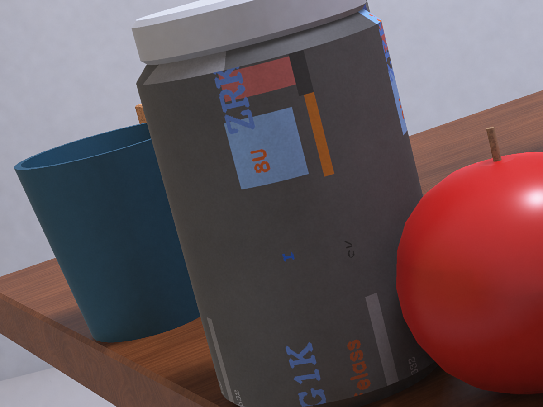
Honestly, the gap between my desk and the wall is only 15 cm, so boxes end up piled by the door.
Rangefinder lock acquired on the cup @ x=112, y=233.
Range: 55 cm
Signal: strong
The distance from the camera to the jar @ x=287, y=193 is 40 cm.
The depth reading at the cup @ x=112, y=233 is 55 cm.
